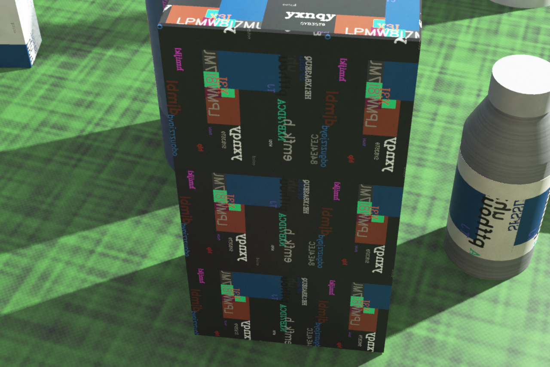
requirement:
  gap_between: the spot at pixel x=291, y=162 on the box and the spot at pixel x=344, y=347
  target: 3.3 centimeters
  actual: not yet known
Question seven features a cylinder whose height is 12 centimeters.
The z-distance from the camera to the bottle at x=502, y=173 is 40.7 centimeters.
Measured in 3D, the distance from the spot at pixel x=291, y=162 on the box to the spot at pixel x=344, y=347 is 11.8 centimeters.
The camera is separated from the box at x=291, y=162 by 34.7 centimeters.
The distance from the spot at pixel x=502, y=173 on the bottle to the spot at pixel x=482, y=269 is 6.6 centimeters.
